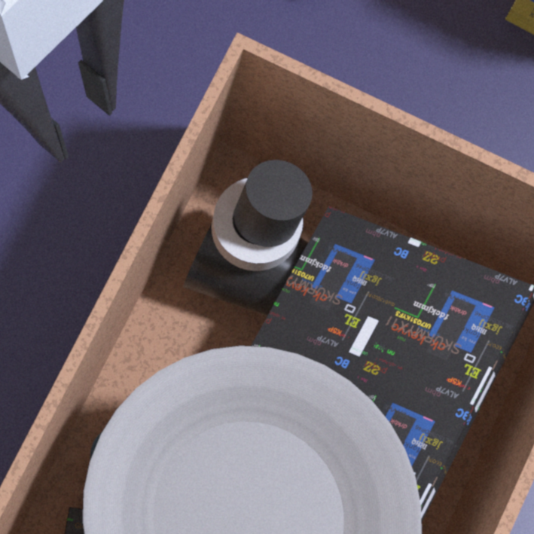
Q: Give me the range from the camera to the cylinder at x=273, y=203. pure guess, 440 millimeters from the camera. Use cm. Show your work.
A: True size ~ 3.9 cm
Edge pixels: (243, 189), (302, 218)
Size in the image = sqrt((302 - 243)**2 + (218 - 189)**2) = 66 px
Focal length ~ 1710 px
Distance from the camera = focal length * true size / size in the image = 1710 * 3.9 / 66 = 101.0 cm
